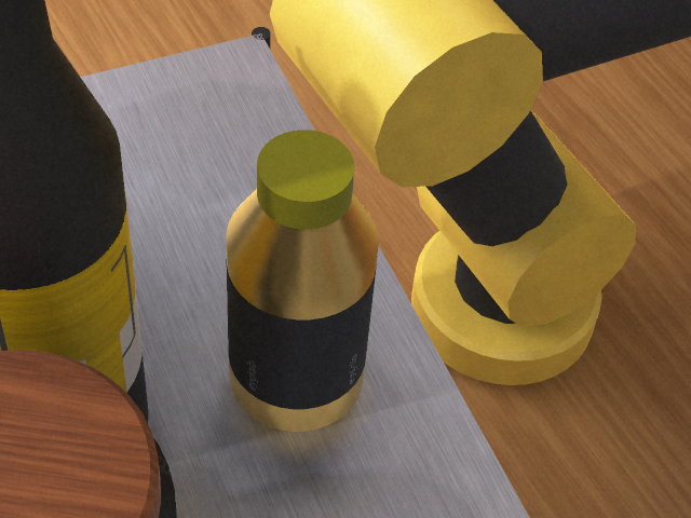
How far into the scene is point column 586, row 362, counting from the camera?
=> Looks like 887 millimeters.
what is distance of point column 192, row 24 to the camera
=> Maybe 1067 millimeters.
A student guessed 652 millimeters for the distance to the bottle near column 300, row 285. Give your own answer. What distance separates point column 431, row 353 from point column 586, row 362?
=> Estimated: 386 millimeters.
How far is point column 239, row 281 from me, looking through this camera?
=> I'd estimate 445 millimeters.
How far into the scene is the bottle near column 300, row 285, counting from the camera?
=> About 434 millimeters from the camera.
